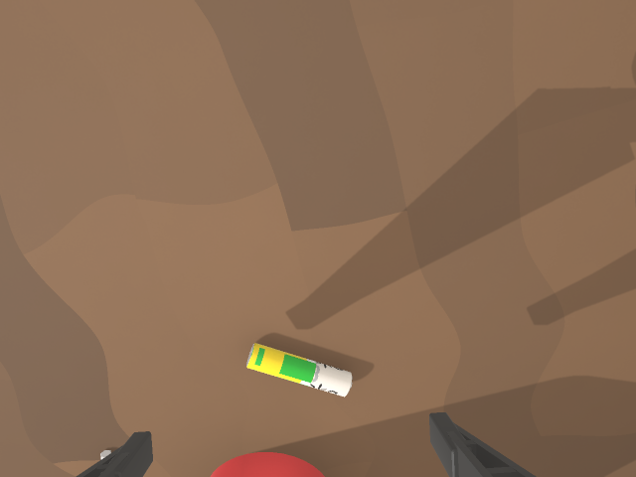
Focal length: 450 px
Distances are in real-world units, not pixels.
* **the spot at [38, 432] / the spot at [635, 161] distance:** 27.8 cm.
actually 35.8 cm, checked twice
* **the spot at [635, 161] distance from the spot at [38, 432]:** 35.8 cm.
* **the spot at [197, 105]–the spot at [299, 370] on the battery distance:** 14.1 cm.
